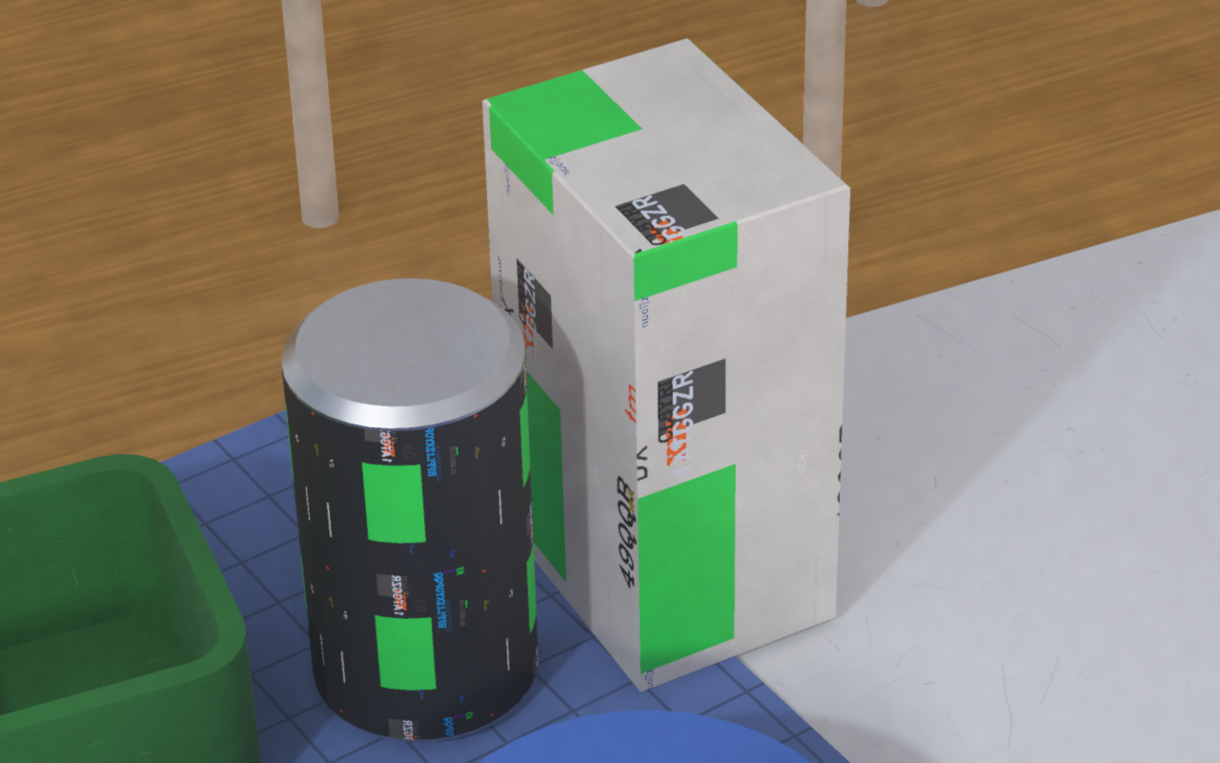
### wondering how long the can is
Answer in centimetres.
13.3

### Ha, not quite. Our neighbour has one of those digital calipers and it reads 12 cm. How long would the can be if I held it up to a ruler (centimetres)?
12

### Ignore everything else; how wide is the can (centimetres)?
5.9

